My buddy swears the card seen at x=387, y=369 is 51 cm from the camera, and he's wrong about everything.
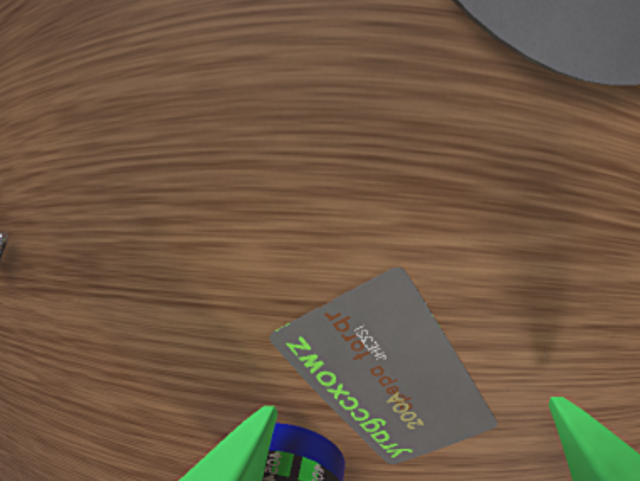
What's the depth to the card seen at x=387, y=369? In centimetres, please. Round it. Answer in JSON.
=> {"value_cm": 12}
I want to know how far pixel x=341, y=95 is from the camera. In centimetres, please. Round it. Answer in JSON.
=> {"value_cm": 9}
